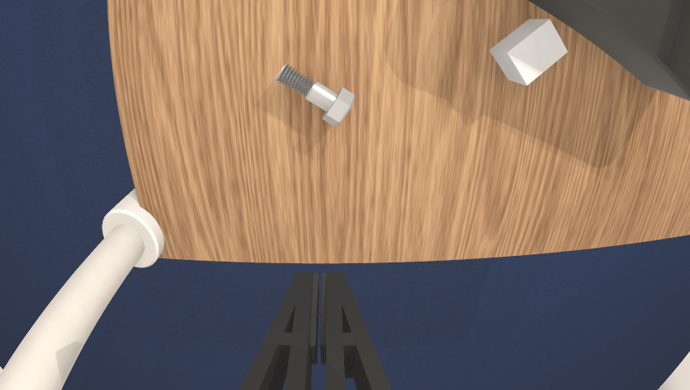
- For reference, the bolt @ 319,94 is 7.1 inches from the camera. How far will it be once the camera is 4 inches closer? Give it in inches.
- 3.1 inches
